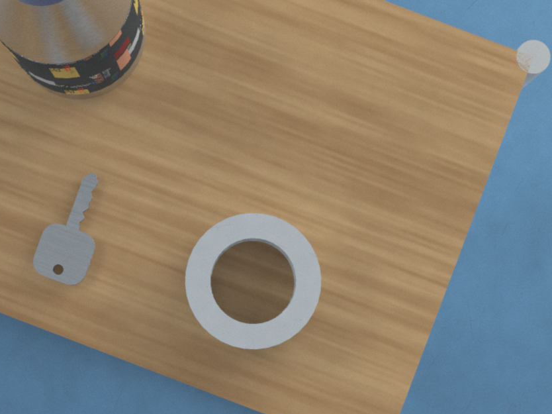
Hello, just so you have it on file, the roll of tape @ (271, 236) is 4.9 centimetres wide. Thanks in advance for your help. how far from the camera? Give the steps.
True size = 4.9 cm (from the question)
Edges: (185, 281), (320, 281)
Apparent size = 320 - 185 = 135 px
Focal length ~ 1740 px
Distance = focal length * true size / apparent size = 1740 * 4.9 / 135 = 63.2 cm
